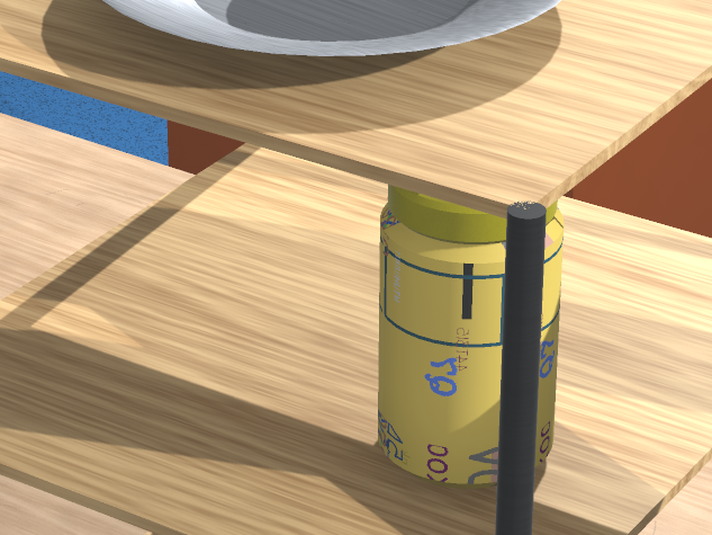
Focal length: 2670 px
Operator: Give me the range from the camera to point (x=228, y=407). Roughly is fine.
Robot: 103 centimeters
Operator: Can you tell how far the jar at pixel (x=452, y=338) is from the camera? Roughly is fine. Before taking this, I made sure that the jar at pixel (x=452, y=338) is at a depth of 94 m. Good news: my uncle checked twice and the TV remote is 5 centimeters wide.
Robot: Roughly 94 centimeters. The 94 m figure must have the wrong number or unit.
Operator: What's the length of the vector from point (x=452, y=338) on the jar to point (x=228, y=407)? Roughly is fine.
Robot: 12 centimeters
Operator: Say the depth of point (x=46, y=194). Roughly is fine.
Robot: 157 centimeters
